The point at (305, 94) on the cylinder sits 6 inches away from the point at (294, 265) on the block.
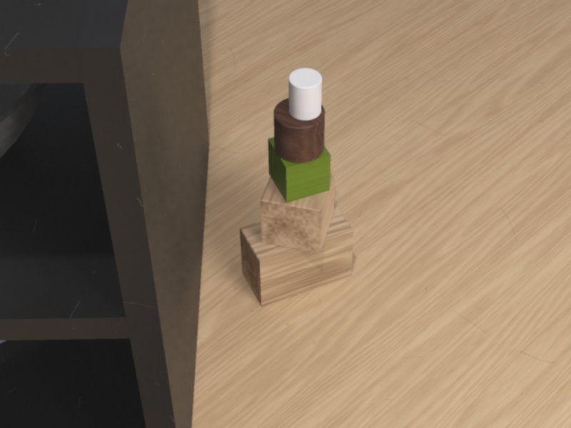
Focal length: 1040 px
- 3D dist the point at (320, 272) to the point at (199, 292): 4 inches
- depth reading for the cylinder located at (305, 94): 27 inches
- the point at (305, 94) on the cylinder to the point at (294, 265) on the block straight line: 6 inches
